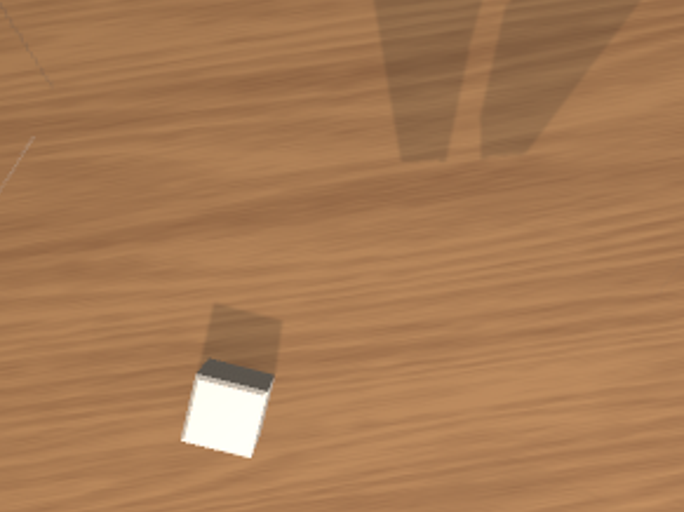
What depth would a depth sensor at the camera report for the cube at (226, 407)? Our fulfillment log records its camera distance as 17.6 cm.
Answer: 17.6 cm
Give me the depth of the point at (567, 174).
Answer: ~18.5 cm
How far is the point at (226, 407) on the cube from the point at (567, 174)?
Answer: ~9.8 cm
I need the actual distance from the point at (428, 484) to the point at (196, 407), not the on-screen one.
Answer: ~6.4 cm
